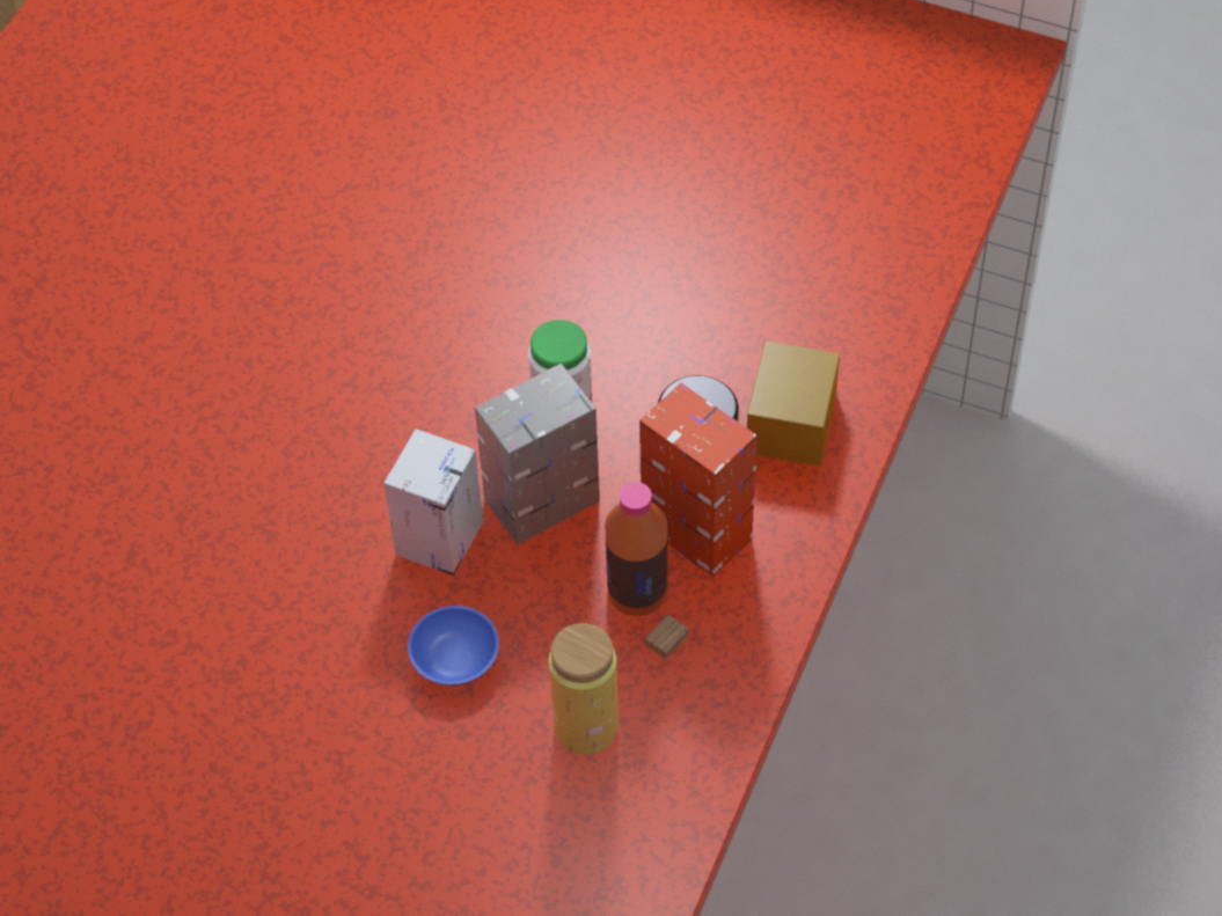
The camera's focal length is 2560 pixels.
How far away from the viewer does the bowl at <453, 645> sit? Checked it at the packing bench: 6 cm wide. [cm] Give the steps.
Real size ≈ 6.0 cm (your figure)
Opposite edges: (423, 675), (483, 615)
Size in pixels = √((483 − 423)² + (675 − 615)²) = 85 px
Depth = focal length × real size / size in pixels = 2560 × 6.0 / 85 = 180.7 cm
